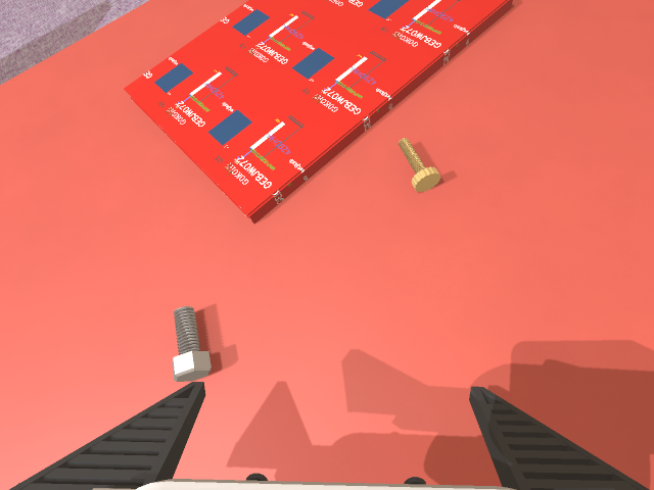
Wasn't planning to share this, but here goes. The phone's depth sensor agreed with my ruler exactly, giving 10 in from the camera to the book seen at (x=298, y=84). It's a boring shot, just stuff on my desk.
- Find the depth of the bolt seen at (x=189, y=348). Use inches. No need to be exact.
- 7 in
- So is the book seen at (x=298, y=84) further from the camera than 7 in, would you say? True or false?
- true
